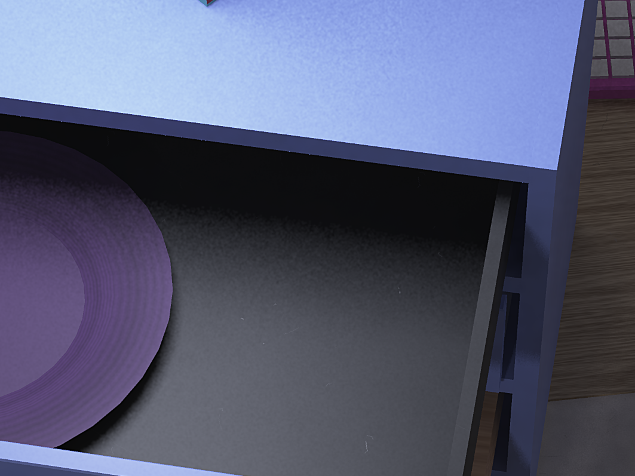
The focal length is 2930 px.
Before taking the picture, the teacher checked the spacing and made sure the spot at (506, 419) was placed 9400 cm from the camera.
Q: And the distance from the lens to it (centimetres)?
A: Roughly 185 cm. The 9400 cm figure must have the wrong number or unit.
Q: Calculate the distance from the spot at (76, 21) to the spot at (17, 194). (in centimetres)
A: Just about 11 cm.
